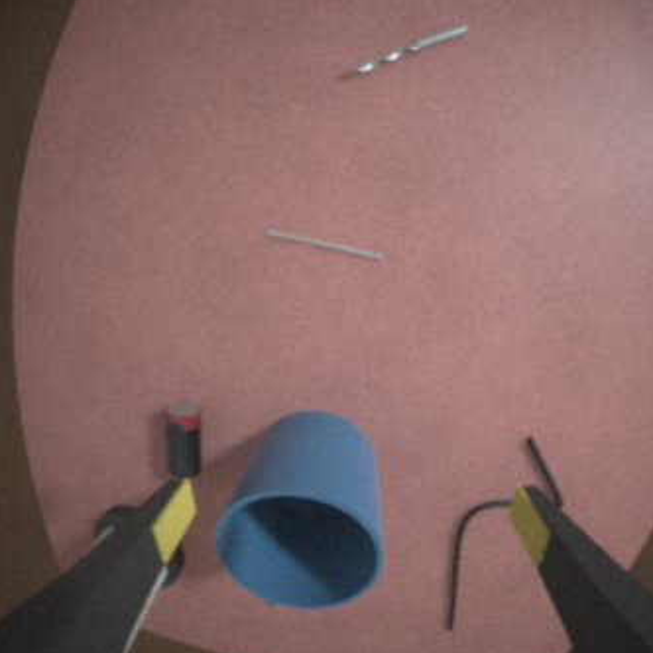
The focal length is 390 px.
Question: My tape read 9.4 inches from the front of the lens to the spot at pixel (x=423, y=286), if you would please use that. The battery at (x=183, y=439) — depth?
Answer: 9.6 inches

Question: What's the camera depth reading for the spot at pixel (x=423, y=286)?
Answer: 9.4 inches

